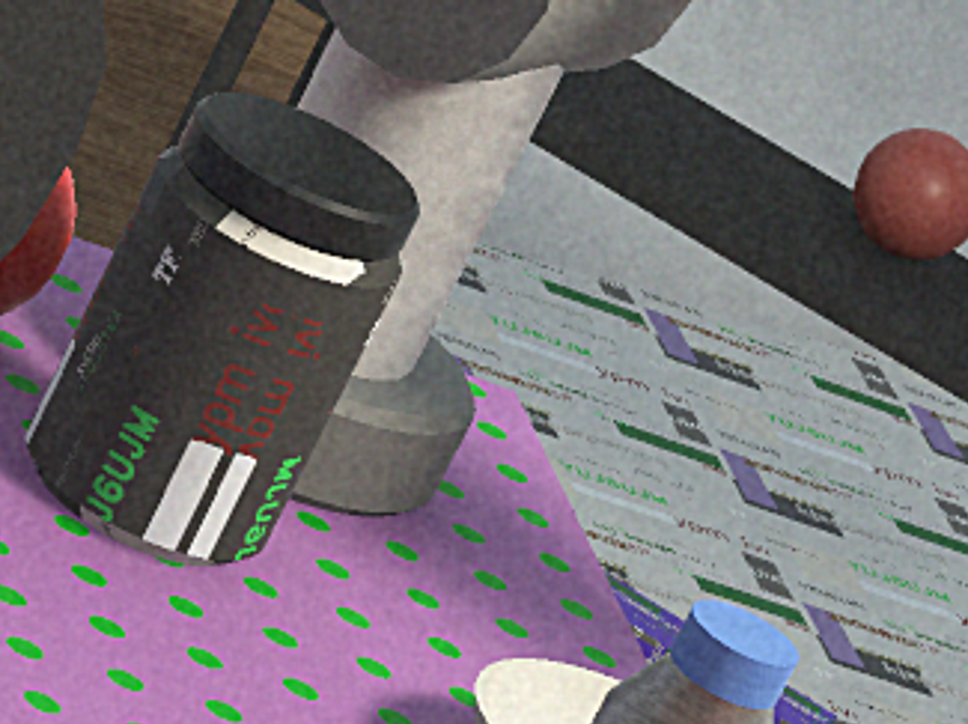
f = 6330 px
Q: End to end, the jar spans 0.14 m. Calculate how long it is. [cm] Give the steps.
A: Real size ≈ 14.0 cm (your figure)
There's nothing to calculate: the length is 14.0 cm.
